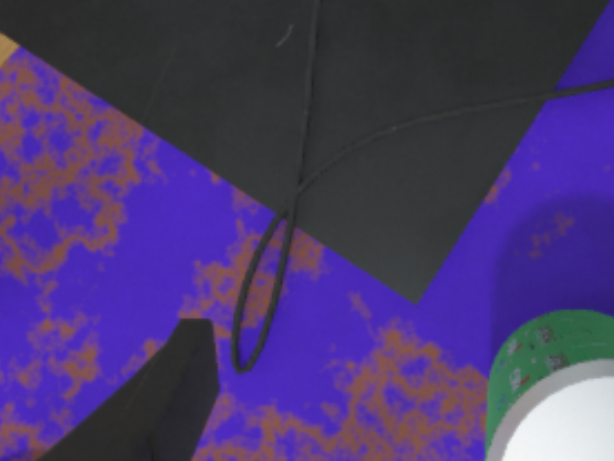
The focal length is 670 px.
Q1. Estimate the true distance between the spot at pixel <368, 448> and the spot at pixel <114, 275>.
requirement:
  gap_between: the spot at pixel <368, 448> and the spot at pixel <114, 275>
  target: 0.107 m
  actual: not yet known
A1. 0.145 m

